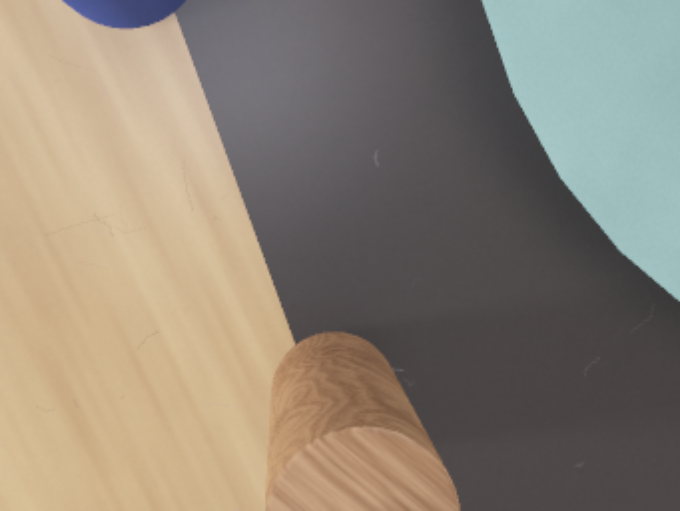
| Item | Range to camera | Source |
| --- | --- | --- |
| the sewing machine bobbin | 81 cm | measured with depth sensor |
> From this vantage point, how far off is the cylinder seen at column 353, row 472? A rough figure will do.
I'd estimate 10 cm.
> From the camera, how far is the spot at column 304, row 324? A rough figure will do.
That's 16 cm.
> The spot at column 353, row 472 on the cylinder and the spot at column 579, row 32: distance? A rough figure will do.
They're about 10 cm apart.
